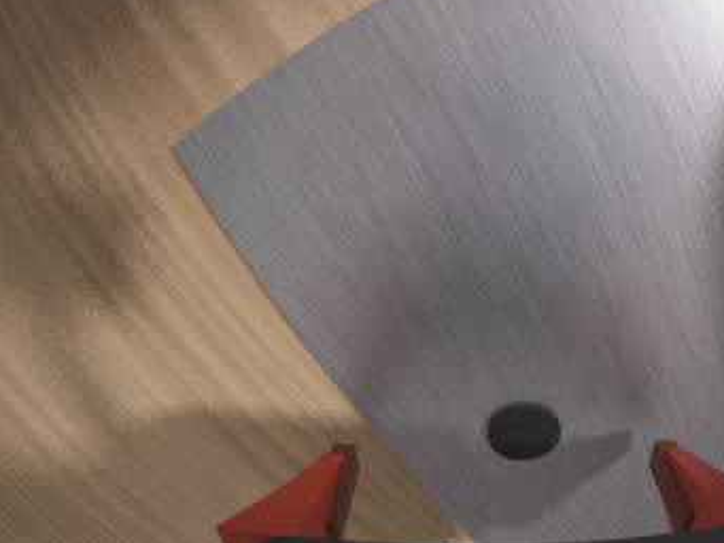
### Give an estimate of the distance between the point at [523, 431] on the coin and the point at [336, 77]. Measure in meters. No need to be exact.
about 0.1m

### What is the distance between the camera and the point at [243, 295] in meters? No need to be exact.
about 0.13m

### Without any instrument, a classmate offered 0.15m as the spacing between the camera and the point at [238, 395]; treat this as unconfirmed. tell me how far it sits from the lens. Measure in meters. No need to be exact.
about 0.14m

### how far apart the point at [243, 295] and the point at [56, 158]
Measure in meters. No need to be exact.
about 0.07m

